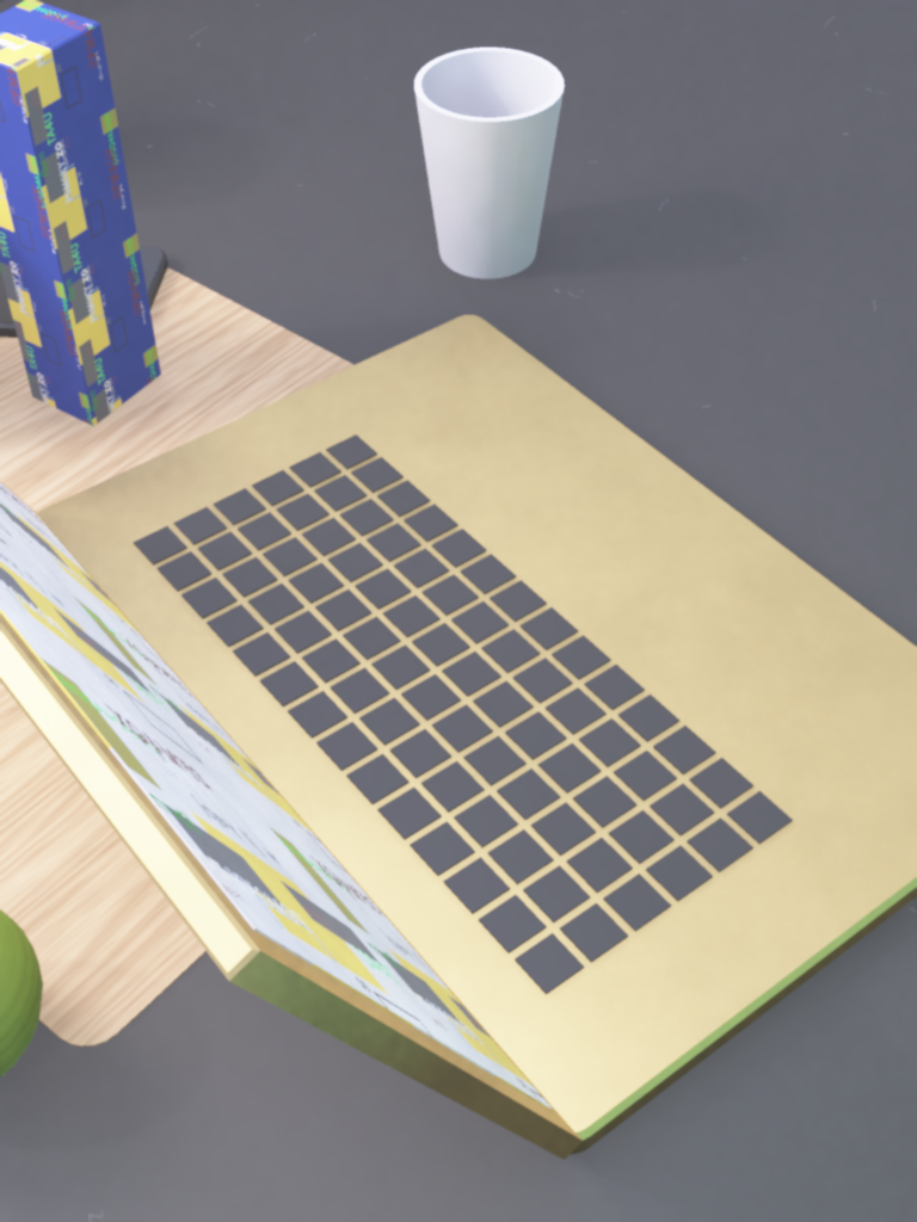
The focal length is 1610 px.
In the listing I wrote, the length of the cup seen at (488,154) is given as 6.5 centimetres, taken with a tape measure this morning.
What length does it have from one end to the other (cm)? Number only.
6.5
